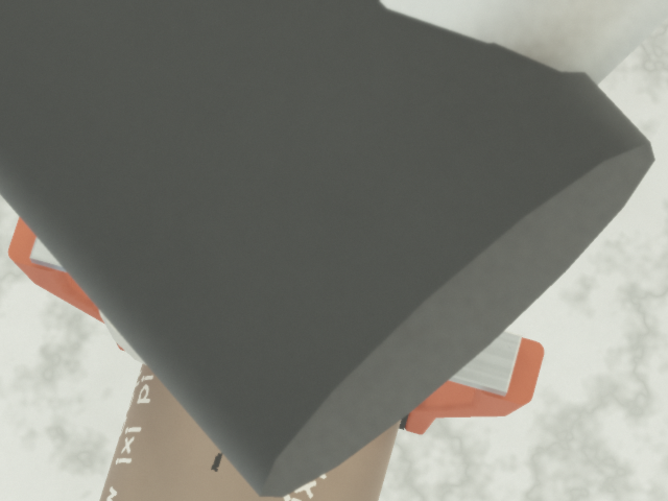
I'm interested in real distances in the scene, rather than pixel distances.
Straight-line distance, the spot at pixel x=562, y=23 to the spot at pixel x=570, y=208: 0.032 meters.
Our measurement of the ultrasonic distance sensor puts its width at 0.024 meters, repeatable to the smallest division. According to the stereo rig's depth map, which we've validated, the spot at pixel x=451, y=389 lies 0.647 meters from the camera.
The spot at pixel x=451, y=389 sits 0.647 meters from the camera.
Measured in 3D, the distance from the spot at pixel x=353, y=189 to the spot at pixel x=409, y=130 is 0.015 meters.
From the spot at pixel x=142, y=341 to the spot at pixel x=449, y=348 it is 0.064 meters.
